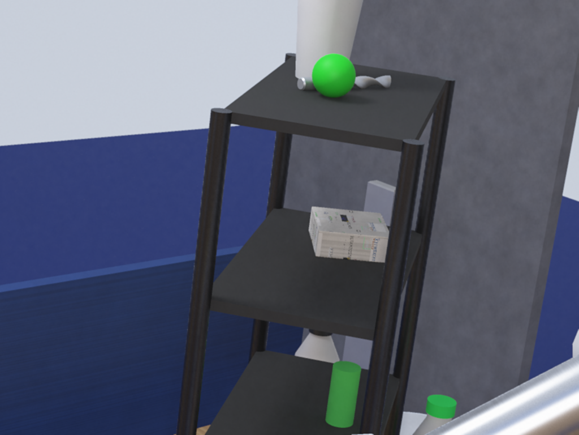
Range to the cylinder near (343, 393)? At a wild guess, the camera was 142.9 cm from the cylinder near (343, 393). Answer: It's roughly 135.9 cm from the lens.
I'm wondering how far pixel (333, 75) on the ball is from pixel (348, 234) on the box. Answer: 18 cm or so.
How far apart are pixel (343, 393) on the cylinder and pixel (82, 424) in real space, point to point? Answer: The distance is about 50.2 cm.
